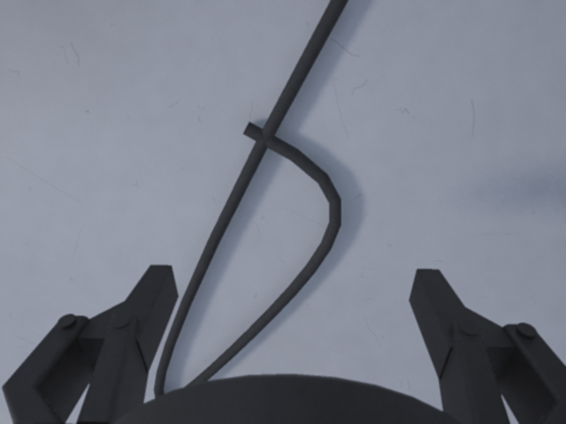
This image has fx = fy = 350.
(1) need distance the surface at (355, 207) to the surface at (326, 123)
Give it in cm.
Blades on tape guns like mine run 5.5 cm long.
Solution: 4.4
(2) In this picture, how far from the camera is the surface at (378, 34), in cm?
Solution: 14.2
